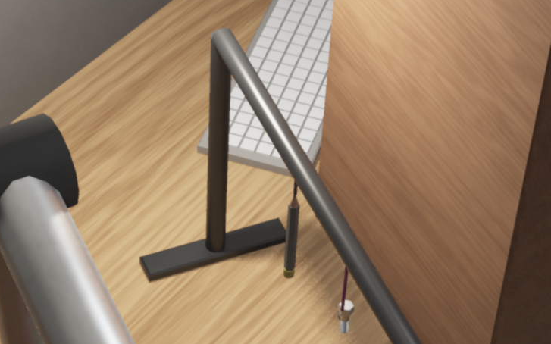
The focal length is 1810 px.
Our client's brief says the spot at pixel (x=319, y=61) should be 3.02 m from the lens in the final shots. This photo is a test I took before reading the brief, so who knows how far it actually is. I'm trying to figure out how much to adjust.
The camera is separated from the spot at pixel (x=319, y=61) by 2.15 m.
